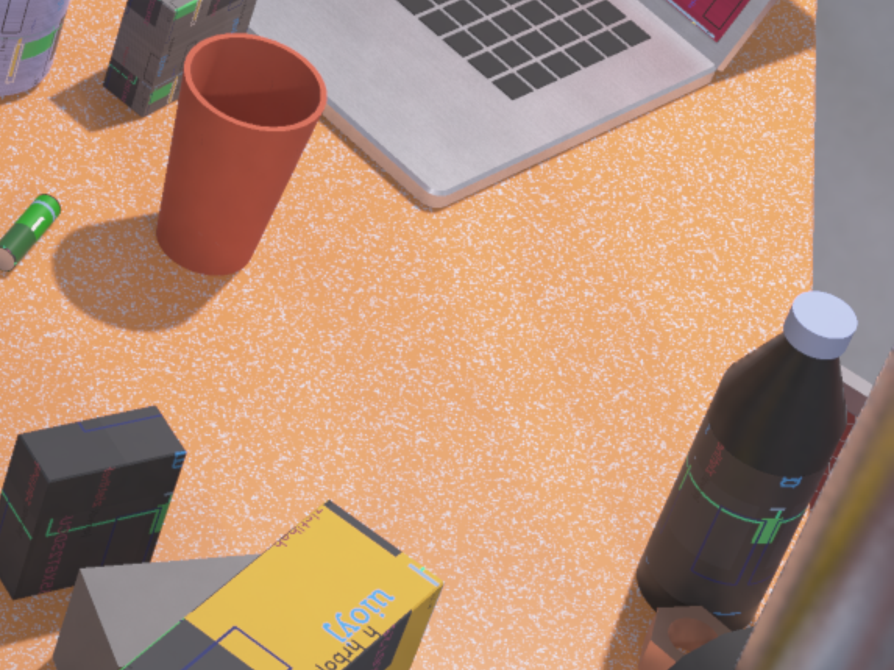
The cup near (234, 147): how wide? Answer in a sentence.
That'd be about 0.2 ft.
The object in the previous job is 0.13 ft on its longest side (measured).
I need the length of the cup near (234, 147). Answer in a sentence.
It's 0.4 ft long.
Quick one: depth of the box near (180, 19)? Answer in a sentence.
That's 6.9 ft.
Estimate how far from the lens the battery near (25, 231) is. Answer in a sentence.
The battery near (25, 231) sits about 6.6 ft away.
